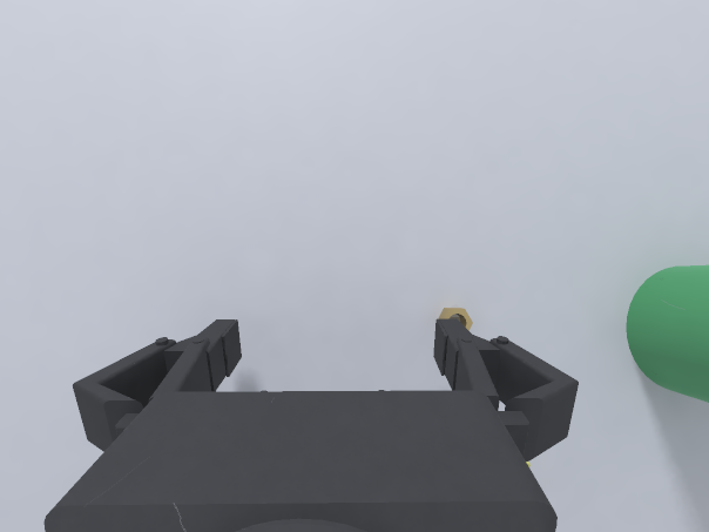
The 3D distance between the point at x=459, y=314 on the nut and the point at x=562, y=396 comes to 8 centimetres.
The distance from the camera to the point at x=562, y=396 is 11 centimetres.
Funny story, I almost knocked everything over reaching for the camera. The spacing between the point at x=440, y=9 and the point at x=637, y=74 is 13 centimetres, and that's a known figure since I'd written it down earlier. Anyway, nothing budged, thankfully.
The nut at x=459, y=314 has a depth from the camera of 18 centimetres.
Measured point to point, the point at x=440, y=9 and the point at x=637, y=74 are 13 centimetres apart.
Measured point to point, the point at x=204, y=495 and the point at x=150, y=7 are 24 centimetres apart.
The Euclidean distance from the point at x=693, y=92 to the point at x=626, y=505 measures 26 centimetres.
